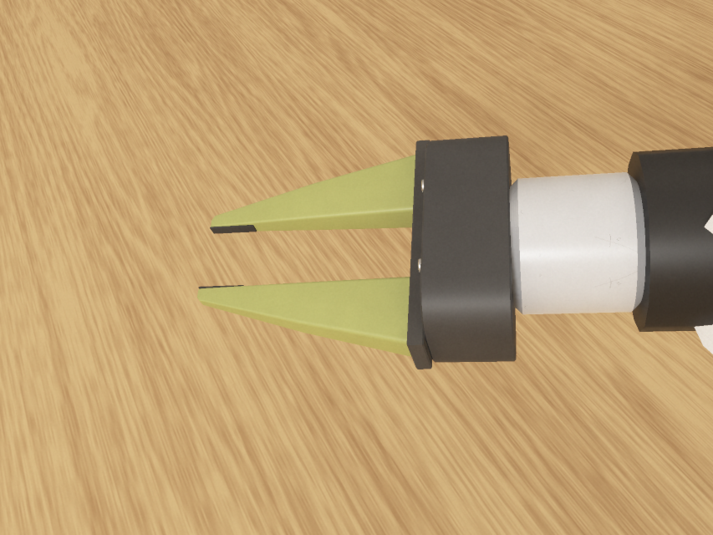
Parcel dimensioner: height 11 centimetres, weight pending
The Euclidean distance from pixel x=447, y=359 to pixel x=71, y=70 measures 67 centimetres.
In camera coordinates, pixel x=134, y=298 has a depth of 53 centimetres.
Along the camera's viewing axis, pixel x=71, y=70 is 81 centimetres out.
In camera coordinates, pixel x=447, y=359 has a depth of 28 centimetres.
